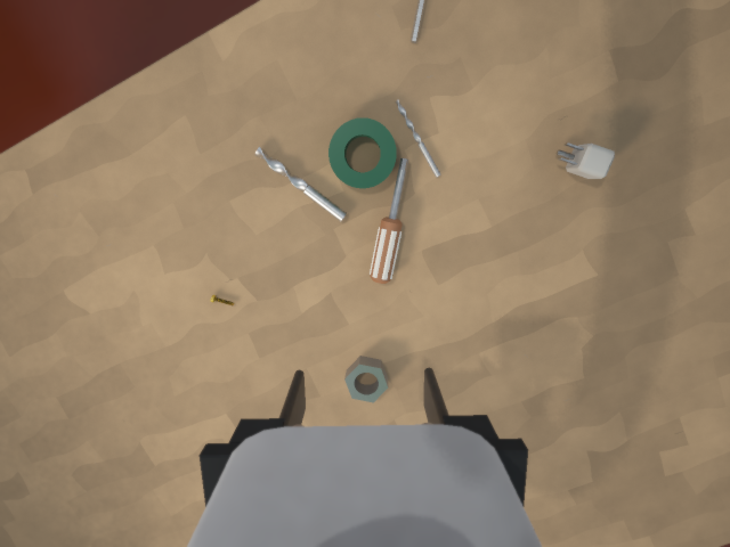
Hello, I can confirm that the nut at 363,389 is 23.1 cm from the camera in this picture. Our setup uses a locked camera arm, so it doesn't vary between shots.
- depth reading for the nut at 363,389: 23.1 cm.
